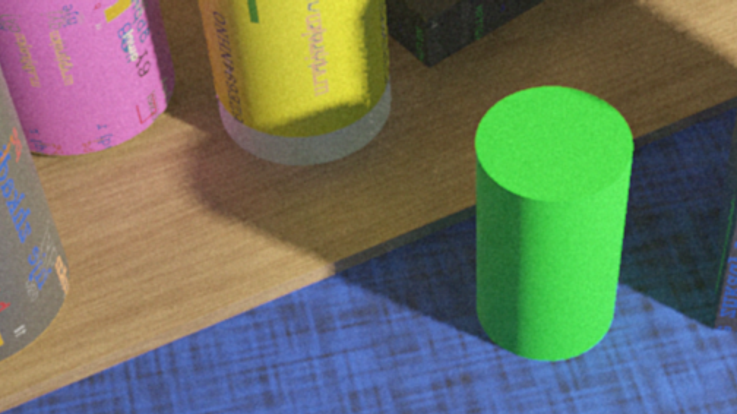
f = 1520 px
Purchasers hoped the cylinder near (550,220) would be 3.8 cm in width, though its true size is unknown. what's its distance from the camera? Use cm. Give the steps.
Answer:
Actual size ≈ 4.7 cm
Endpoints: (477, 223), (622, 223)
Size in pixels = 622 - 477 = 145 px
Distance from the camera = focal length × actual size / size in pixels = 1520 × 4.7 / 145 = 49.3 cm
